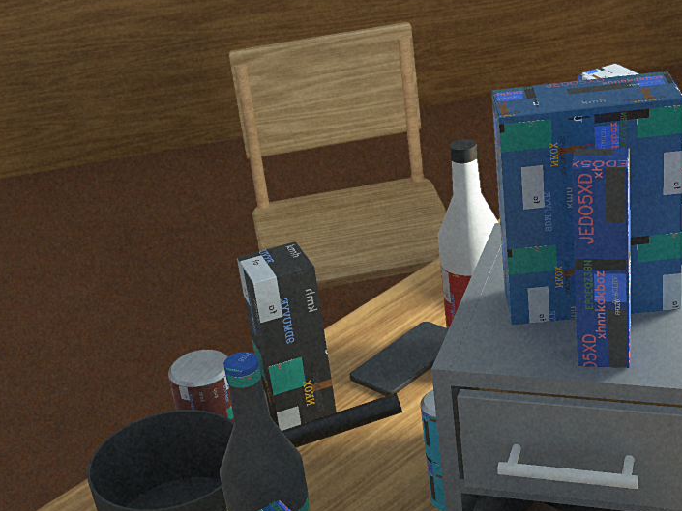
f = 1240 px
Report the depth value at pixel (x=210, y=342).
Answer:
The distance between the lens and pixel (x=210, y=342) is 334.8 centimeters.
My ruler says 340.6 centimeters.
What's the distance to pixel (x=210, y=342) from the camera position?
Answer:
In camera coordinates, pixel (x=210, y=342) has a depth of 340.6 centimeters.
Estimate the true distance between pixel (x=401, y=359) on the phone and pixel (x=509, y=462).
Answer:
Measured point to point, pixel (x=401, y=359) on the phone and pixel (x=509, y=462) are 51 centimeters apart.
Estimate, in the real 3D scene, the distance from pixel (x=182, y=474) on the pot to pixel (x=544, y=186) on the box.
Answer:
Straight-line distance, pixel (x=182, y=474) on the pot to pixel (x=544, y=186) on the box: 59.2 centimeters.
